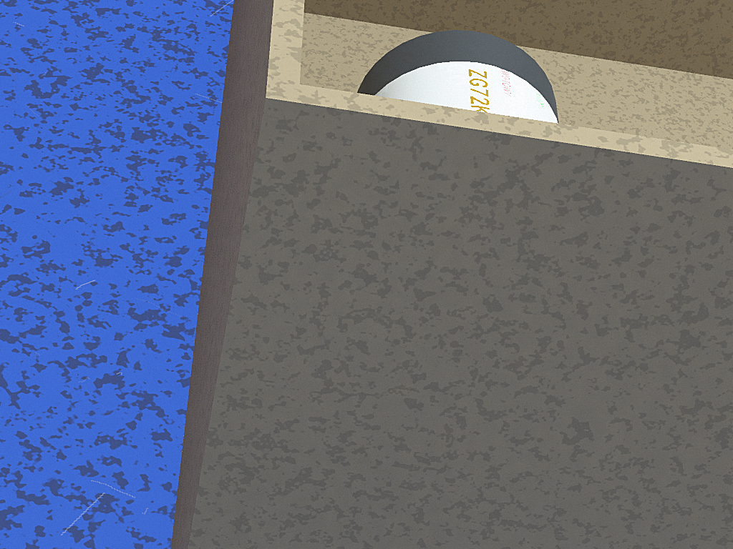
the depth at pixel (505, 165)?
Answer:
24 cm.
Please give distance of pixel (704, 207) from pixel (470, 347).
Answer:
4 cm.
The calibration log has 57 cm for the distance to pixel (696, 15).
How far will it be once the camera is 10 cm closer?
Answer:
47 cm.
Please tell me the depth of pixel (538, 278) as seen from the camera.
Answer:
25.3 cm.
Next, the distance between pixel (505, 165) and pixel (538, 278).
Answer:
2 cm.
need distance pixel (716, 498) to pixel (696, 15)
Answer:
31.5 cm.
